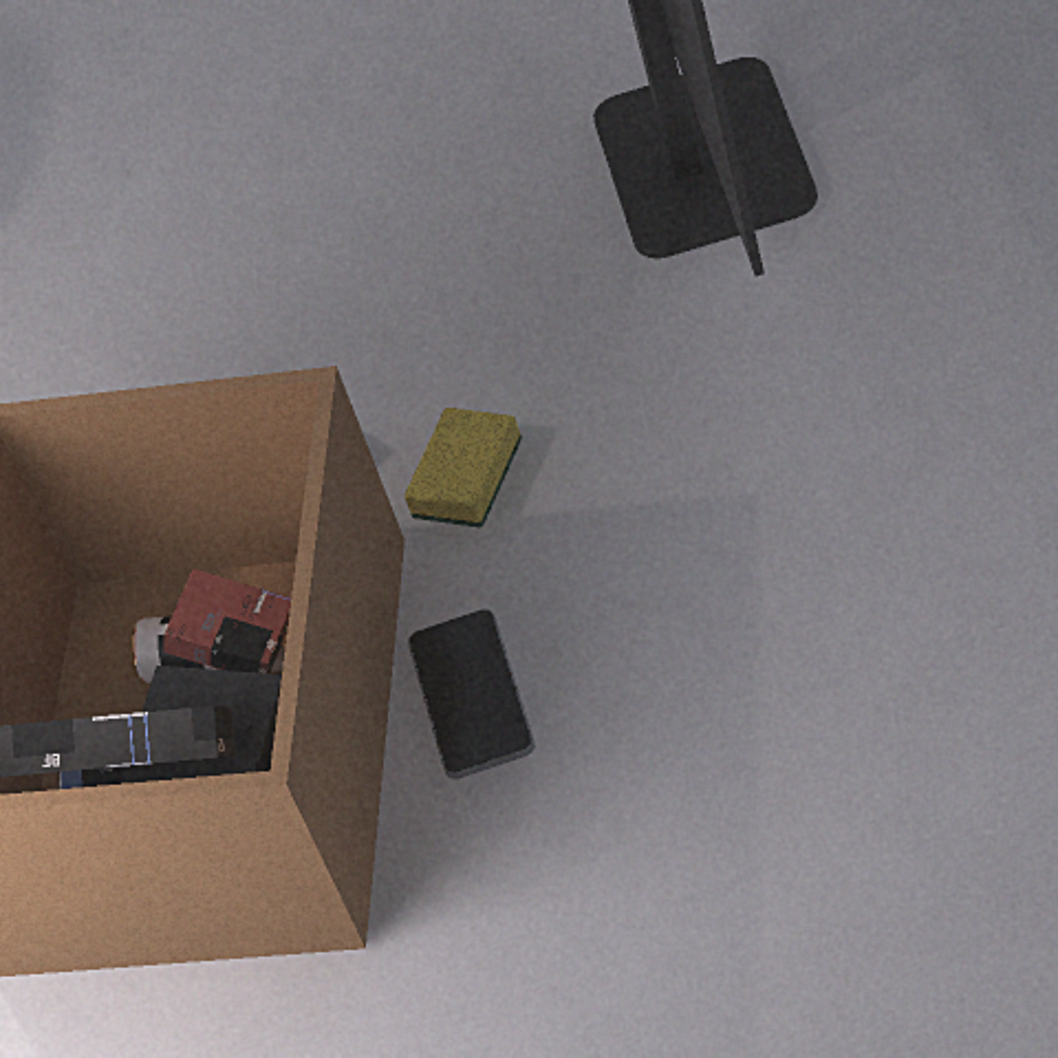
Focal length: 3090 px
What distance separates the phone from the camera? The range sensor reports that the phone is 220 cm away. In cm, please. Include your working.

Distance from the camera ≈ 220.0 cm (your figure)
No estimate is needed, so the answer is 220.0 cm.
